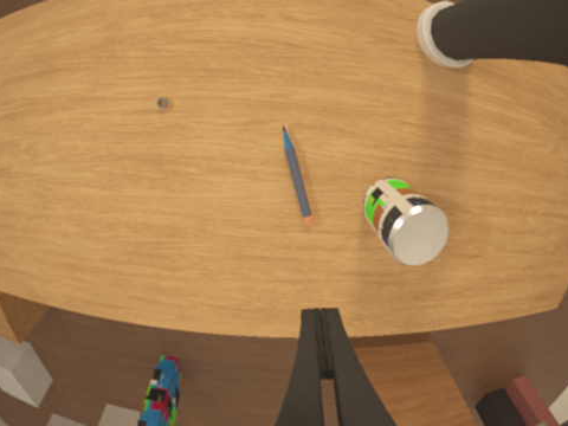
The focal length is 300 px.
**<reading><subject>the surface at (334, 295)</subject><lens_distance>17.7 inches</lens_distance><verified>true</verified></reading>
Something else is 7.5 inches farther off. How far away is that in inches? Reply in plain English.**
It works out to 25.2 inches.

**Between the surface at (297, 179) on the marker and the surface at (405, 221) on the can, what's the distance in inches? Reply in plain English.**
5.6 inches

